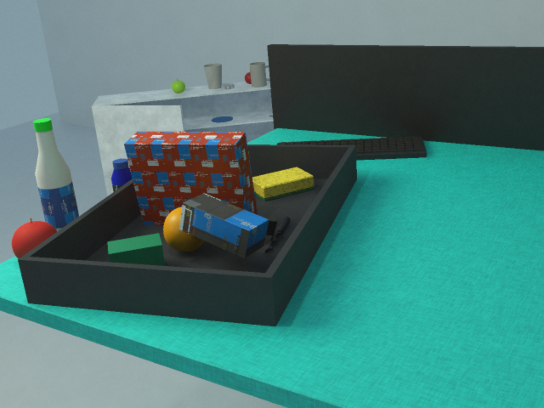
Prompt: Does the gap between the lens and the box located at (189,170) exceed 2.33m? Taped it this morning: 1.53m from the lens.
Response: No

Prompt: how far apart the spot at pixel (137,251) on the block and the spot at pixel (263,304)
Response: 0.33m

